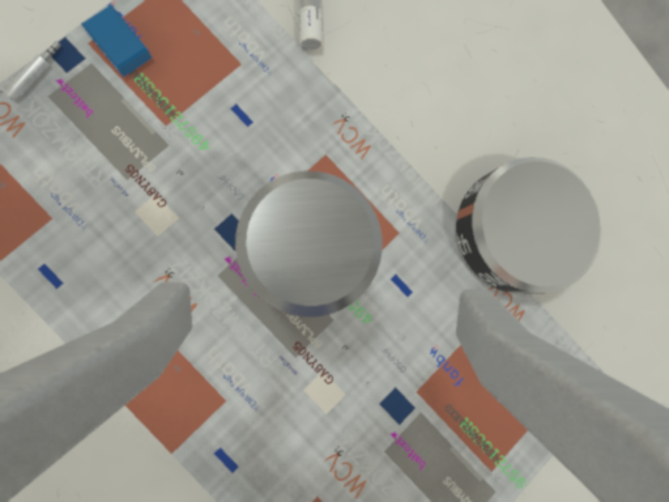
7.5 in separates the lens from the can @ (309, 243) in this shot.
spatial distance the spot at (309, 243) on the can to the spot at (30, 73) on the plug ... 10.7 in.
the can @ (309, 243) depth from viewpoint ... 7.5 in.
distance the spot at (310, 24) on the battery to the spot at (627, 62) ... 11 in.
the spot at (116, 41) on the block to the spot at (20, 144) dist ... 3.9 in.
